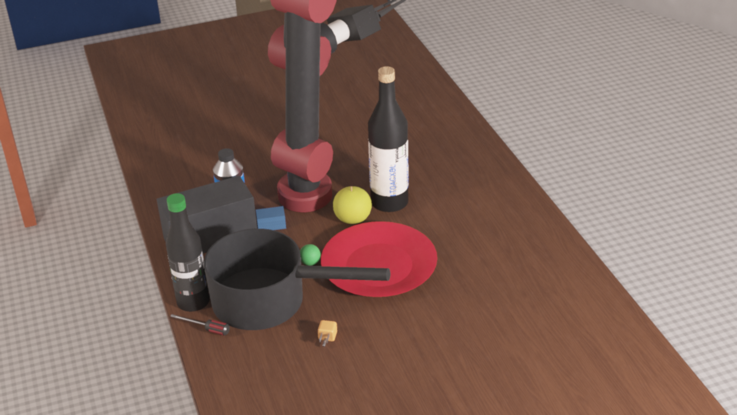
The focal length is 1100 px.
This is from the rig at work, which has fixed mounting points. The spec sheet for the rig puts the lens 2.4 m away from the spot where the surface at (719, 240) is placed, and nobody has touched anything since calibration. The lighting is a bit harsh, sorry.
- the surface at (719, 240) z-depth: 2.4 m
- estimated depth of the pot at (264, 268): 1.5 m
